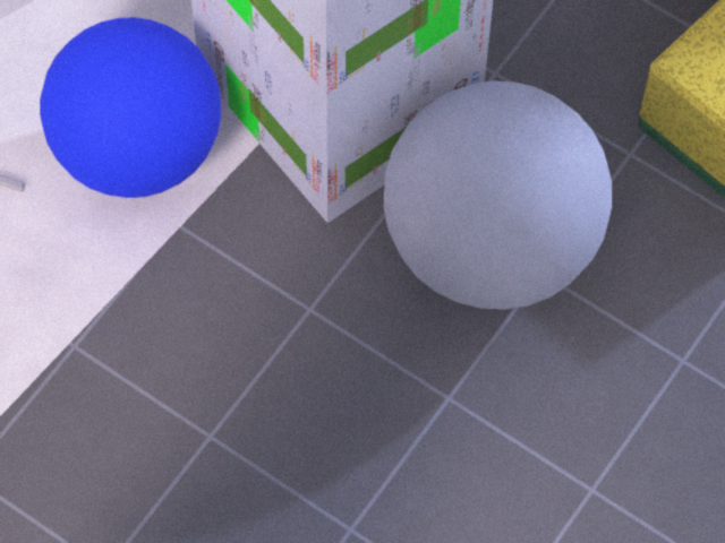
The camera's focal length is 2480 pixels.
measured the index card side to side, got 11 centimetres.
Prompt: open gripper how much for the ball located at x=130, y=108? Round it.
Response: 6 centimetres

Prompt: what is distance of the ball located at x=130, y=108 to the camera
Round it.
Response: 75 centimetres

